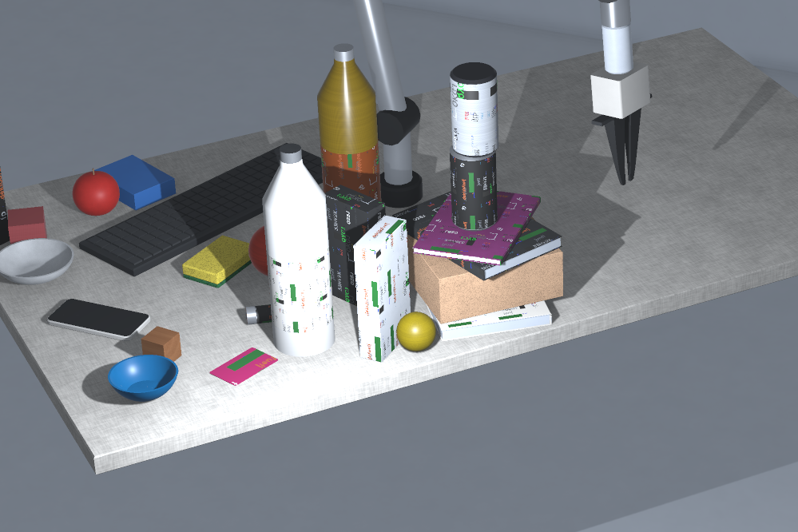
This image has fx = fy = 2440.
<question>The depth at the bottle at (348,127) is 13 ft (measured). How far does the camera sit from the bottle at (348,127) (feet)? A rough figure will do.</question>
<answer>13 ft from the camera.</answer>
